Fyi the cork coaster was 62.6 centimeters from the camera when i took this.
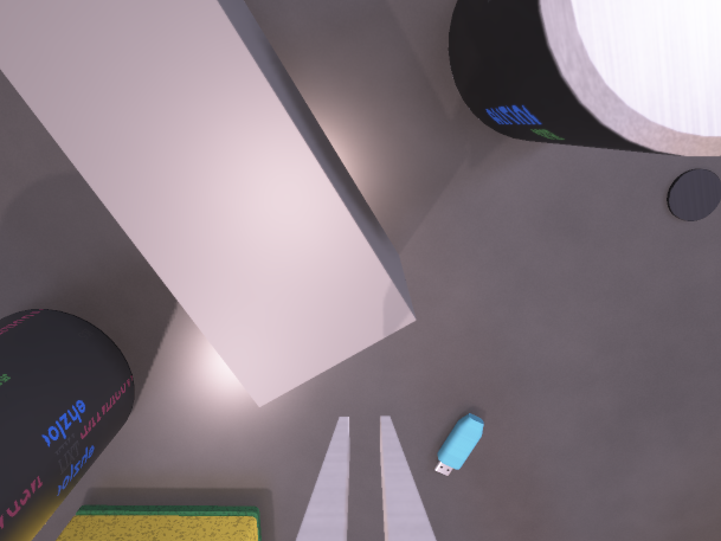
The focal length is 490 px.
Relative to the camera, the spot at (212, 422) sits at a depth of 24.1 centimeters.
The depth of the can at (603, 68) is 9.2 centimeters.
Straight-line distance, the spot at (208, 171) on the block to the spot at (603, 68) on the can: 9.6 centimeters.
